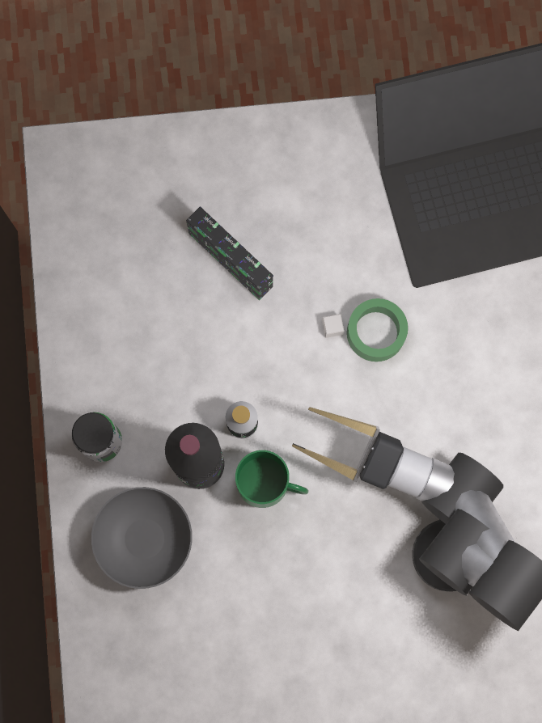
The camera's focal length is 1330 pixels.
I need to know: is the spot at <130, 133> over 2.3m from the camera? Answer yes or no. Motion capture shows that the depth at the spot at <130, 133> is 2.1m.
No.

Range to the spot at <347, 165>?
About 2.1m.

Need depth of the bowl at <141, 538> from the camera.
About 2m.

